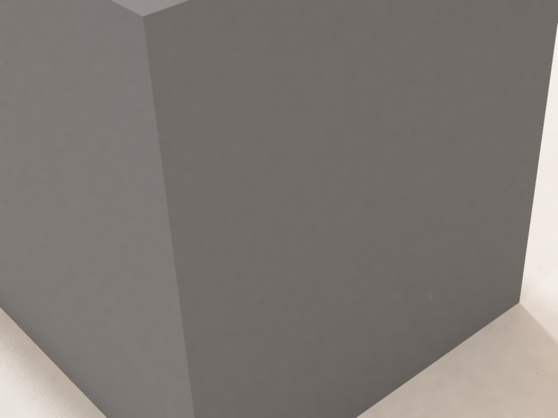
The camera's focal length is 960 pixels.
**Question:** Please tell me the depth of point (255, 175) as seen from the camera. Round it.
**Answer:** about 32cm

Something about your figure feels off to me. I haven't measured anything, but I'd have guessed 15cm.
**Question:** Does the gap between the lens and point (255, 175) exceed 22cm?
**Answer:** yes

